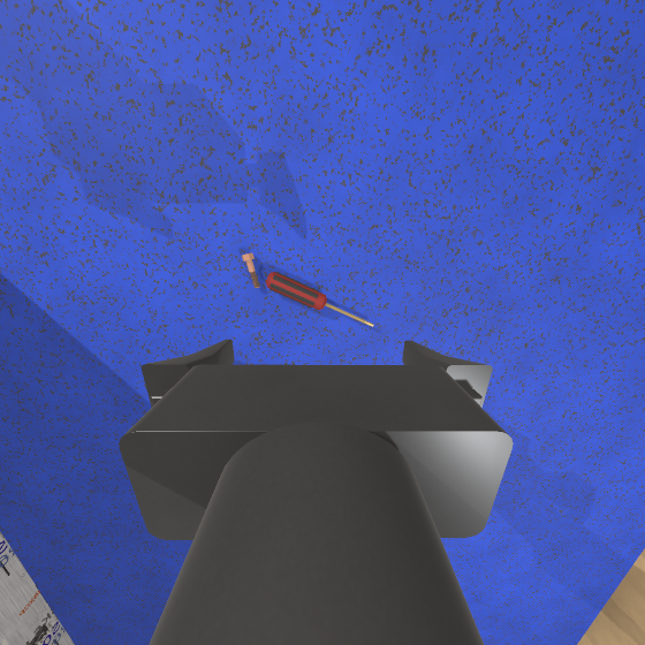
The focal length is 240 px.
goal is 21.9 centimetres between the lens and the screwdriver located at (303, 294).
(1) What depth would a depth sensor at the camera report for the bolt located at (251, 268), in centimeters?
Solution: Approx. 21.8 centimetres
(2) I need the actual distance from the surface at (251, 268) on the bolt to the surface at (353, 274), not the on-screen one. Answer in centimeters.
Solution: Approx. 9.6 centimetres
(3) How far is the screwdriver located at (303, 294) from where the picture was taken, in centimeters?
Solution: Approx. 21.8 centimetres
